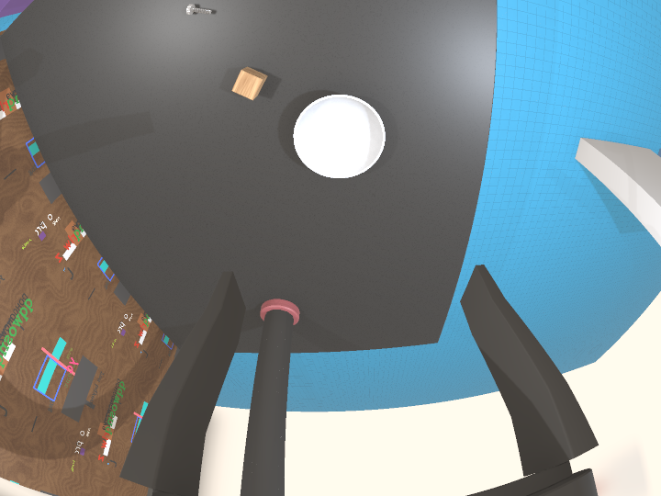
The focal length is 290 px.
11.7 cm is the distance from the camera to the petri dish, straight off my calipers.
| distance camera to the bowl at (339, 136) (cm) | 38.3 |
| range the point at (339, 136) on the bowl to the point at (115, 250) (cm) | 54.5 |
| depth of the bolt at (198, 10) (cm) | 25.2 |
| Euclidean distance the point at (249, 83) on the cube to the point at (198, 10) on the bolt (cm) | 12.4 |
